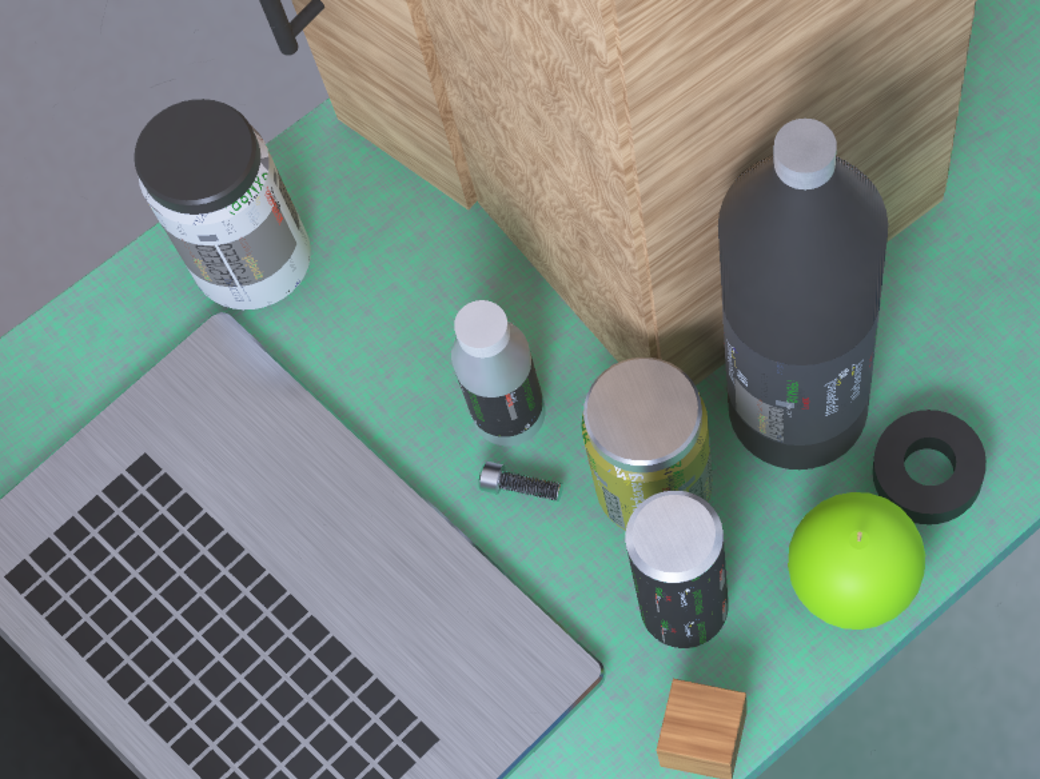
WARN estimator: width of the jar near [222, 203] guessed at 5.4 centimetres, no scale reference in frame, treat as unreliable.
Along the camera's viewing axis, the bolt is 120.5 centimetres out.
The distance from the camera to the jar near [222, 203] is 113.9 centimetres.
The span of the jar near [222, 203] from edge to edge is 7.5 centimetres.
